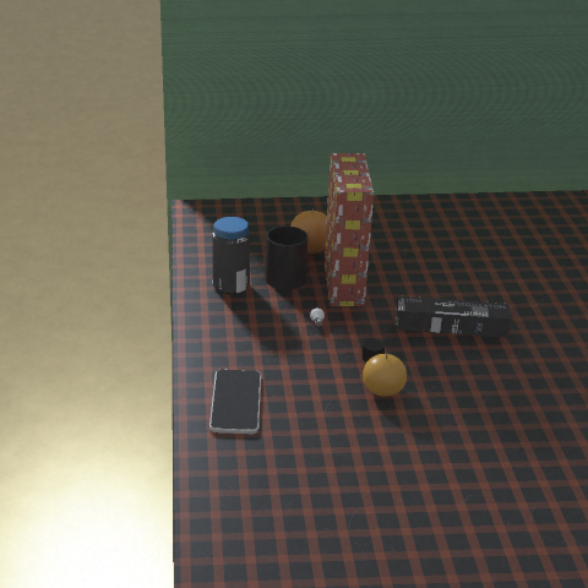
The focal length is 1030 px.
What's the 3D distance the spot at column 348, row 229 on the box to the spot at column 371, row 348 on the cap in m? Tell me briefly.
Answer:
Around 0.21 metres, point to point.
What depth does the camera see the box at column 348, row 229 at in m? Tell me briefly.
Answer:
1.69 metres.
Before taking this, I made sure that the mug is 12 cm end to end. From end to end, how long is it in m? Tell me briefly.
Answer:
0.12 metres.
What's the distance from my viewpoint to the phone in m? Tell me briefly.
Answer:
The camera is 1.59 metres from the phone.
